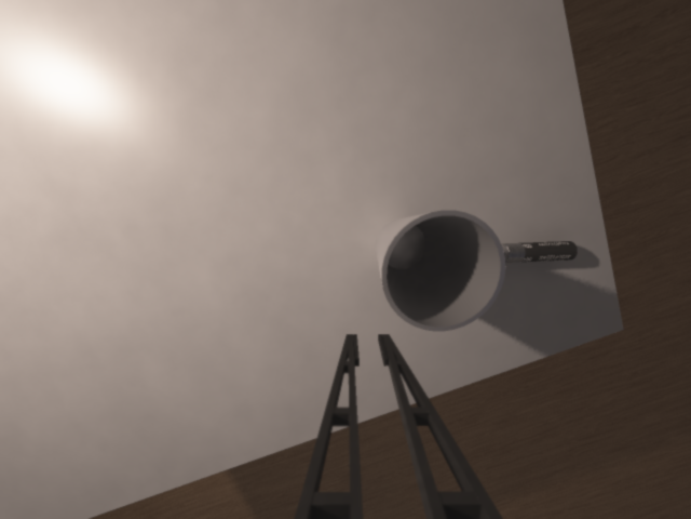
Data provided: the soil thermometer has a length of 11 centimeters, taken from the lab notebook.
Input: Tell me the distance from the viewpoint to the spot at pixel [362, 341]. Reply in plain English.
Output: Approximately 28.5 centimeters.
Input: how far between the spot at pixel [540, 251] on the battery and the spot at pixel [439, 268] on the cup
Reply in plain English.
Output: Roughly 10.5 centimeters.
